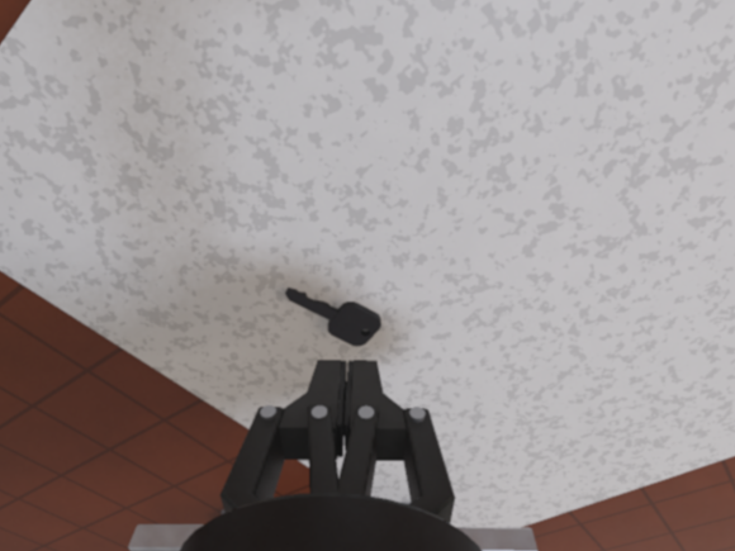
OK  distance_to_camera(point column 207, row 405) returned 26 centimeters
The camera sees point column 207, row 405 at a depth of 26 centimeters.
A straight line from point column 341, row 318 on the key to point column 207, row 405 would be 10.4 centimeters long.
